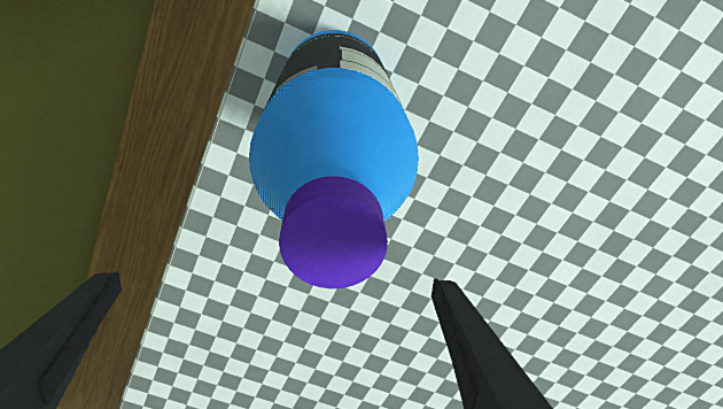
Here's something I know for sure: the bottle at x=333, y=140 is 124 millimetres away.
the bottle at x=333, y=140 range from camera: 124 millimetres
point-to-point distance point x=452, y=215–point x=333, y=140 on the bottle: 177 millimetres
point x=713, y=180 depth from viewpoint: 287 millimetres
